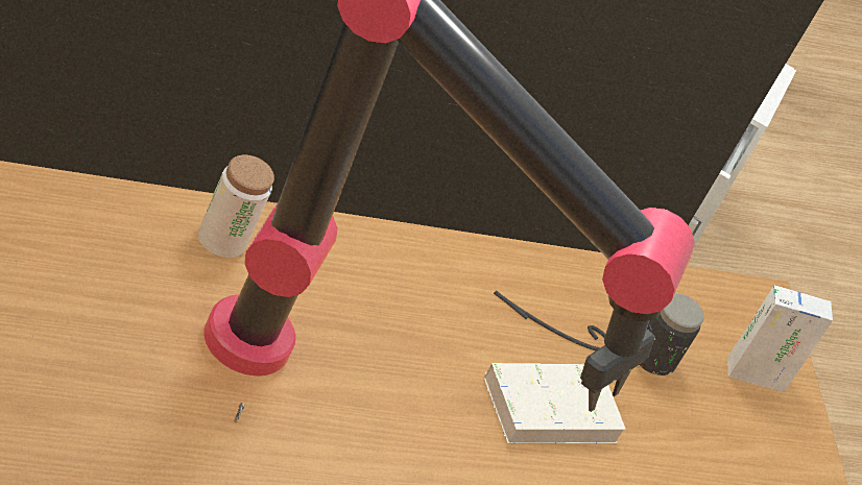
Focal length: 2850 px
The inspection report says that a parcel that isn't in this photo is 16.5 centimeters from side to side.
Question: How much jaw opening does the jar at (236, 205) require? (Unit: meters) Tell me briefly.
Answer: Around 0.07 meters across.

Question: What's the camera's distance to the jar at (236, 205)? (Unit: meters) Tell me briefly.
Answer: Looks like 3.84 meters.

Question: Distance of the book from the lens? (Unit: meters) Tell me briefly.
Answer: 3.92 meters or so.

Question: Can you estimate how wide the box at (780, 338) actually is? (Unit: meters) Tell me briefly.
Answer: 0.1 meters

